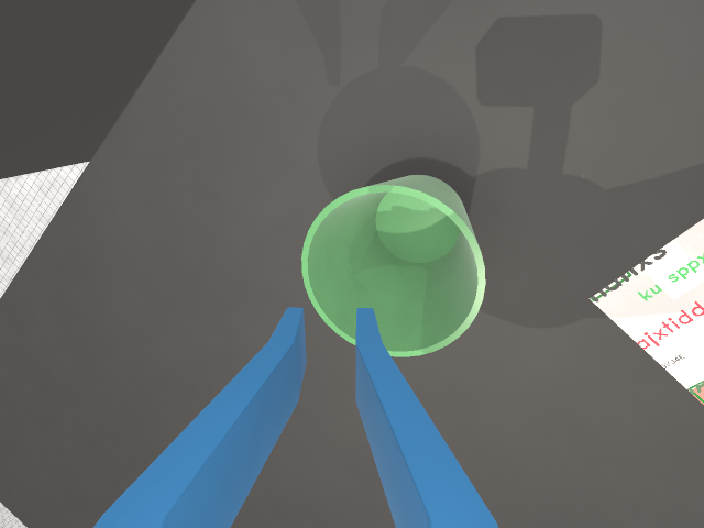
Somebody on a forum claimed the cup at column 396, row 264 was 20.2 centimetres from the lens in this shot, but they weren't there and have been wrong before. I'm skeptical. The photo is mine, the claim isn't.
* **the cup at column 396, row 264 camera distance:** 26.8 centimetres
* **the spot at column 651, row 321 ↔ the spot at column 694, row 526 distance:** 15.8 centimetres
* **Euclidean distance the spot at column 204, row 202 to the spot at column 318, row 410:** 18.3 centimetres
